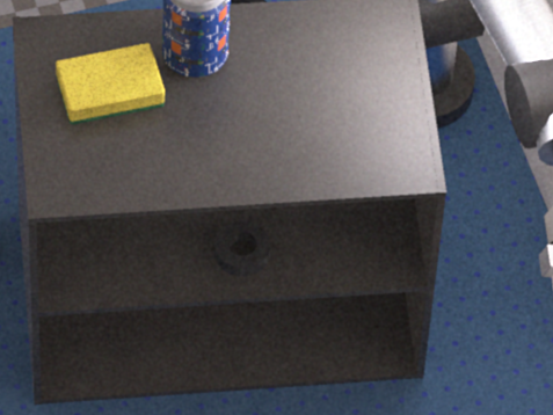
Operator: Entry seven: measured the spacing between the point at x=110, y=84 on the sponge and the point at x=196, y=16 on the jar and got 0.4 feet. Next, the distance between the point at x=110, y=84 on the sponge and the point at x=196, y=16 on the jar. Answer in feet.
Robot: 0.4 feet
